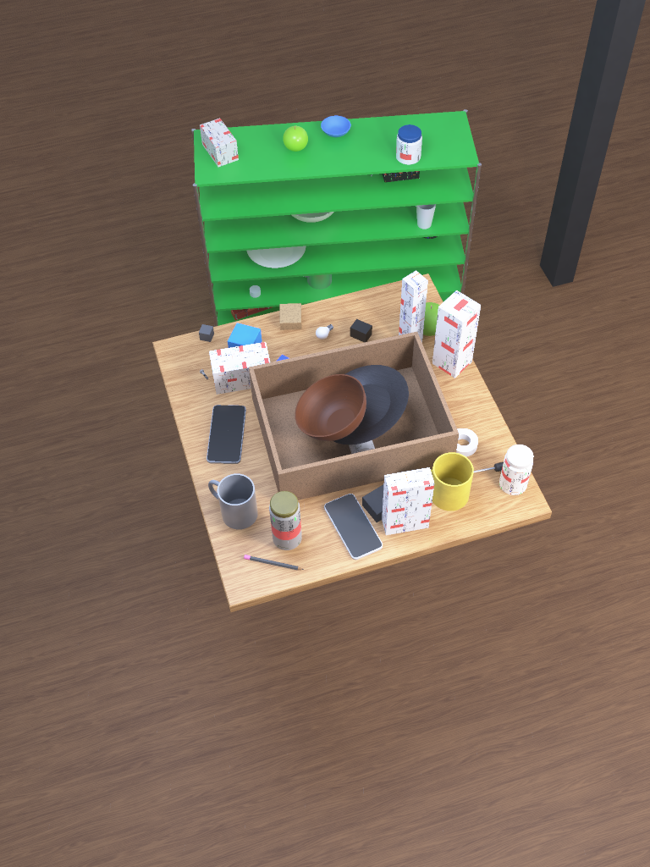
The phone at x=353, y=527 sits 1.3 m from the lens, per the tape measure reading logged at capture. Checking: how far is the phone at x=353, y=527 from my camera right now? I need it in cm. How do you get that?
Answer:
Depth ≈ 130.0 cm, as given
No estimate is needed, so the answer is 130.0 cm.
